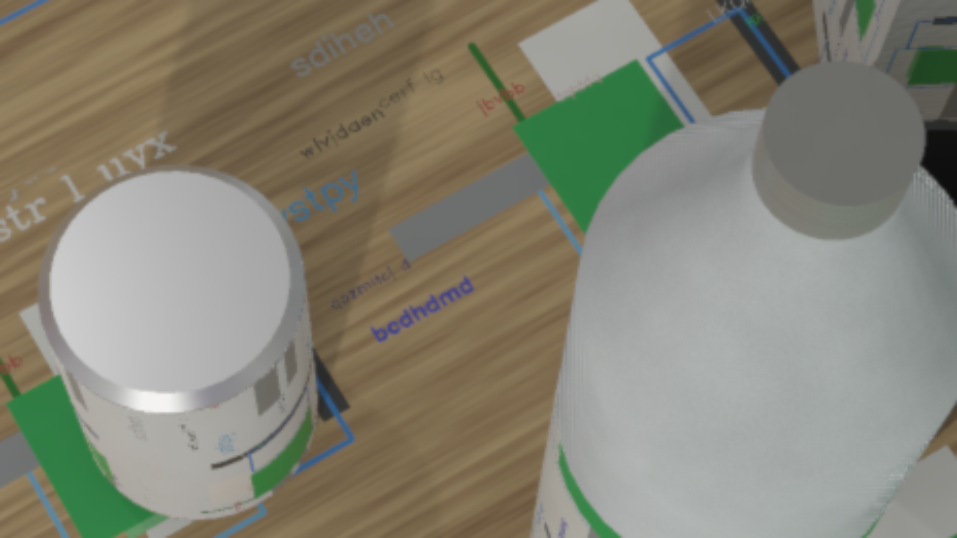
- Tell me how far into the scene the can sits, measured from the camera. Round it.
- About 65cm from the camera.
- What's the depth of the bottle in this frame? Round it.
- 49cm from the camera.
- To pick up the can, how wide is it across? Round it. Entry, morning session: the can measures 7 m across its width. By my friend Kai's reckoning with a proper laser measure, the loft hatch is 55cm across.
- 7 m can't be right. It looks like about 7cm.
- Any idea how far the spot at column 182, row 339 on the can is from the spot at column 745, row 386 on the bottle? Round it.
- Approximately 20cm.
